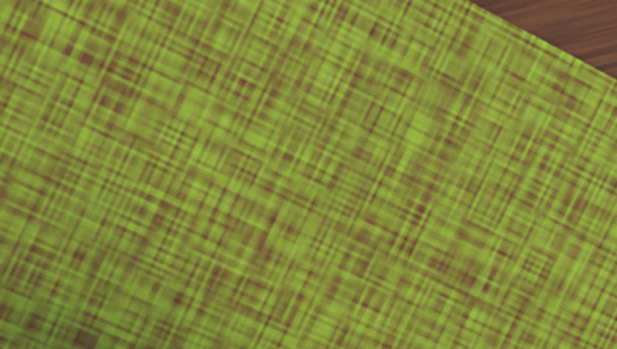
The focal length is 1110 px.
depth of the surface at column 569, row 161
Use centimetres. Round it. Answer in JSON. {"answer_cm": 28}
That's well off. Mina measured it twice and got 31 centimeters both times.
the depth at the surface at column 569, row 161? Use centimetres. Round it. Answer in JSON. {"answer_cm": 31}
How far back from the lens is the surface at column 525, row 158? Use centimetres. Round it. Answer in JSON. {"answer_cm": 31}
